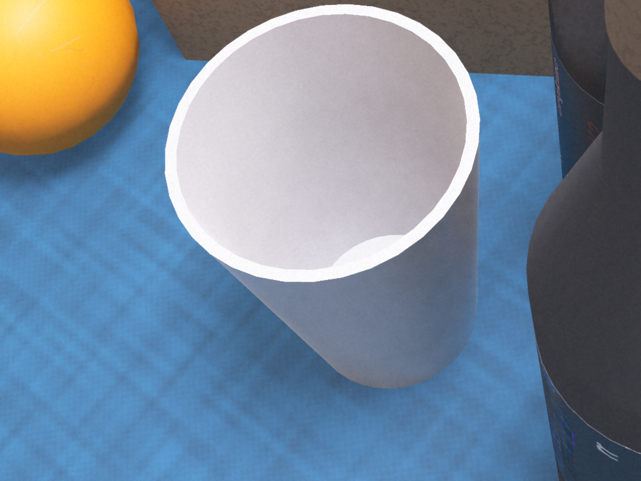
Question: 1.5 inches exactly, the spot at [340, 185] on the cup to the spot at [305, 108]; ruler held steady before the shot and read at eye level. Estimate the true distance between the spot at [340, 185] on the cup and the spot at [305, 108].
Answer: I get 1.5 inches.

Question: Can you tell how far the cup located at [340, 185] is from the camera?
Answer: That's 13.9 inches.

